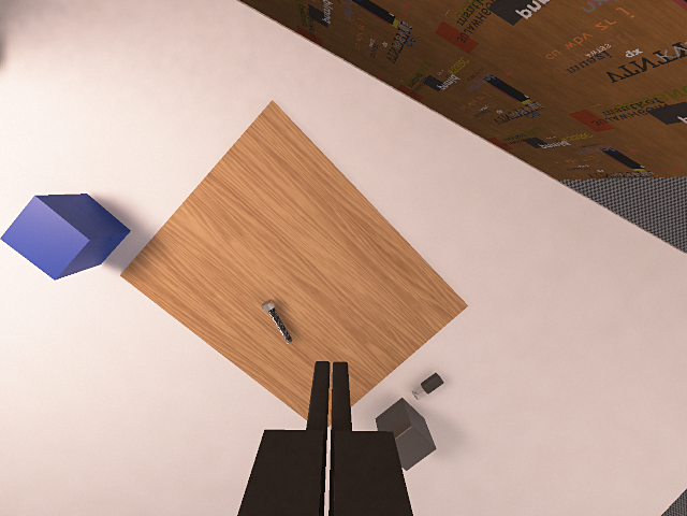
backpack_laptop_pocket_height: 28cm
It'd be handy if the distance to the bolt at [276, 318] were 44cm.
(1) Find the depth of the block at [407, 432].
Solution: Around 32.5cm
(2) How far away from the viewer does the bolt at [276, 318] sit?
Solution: Around 32.1cm
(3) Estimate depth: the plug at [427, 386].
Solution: Around 35.2cm
